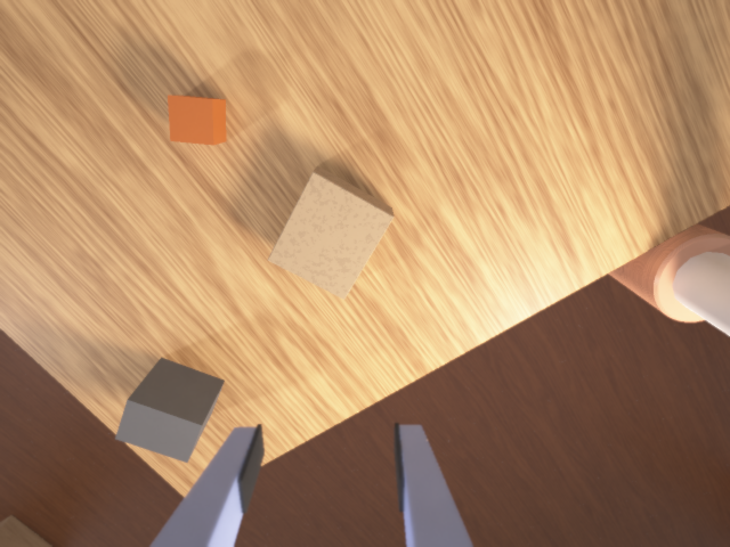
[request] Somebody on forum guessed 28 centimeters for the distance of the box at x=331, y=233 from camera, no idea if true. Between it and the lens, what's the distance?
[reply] 39 centimeters.
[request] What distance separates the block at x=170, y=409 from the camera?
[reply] That's 42 centimeters.
